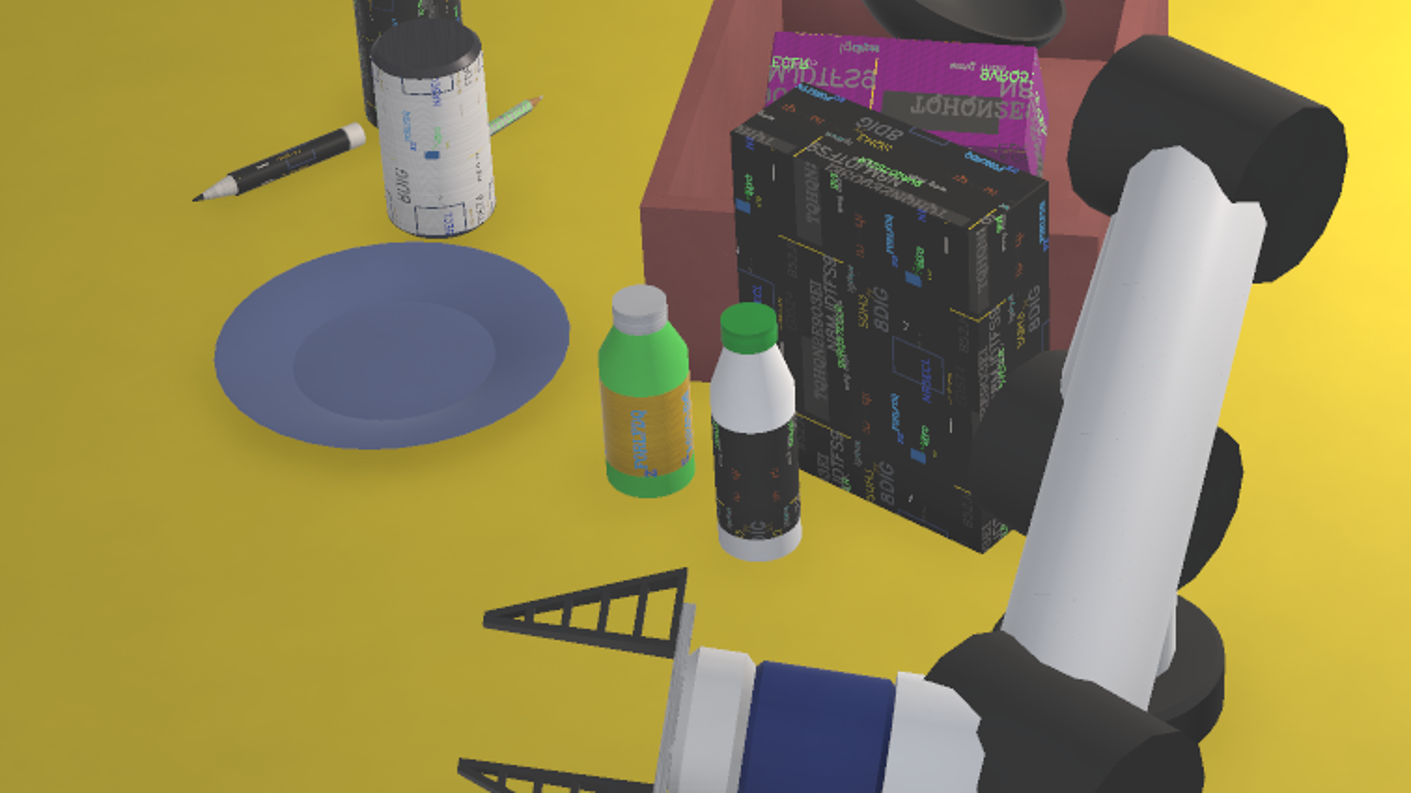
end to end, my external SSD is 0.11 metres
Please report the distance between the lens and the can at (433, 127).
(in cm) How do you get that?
Physical size ≈ 13.3 cm
Edge pixels: (423, 20), (443, 237)
Size in the image = √((443 − 423)² + (237 − 20)²) = 218 px
Focal length ≈ 4530 px
Distance = focal length × physical size ÷ size in the image = 4530 × 13.3 ÷ 218 = 276.4 cm
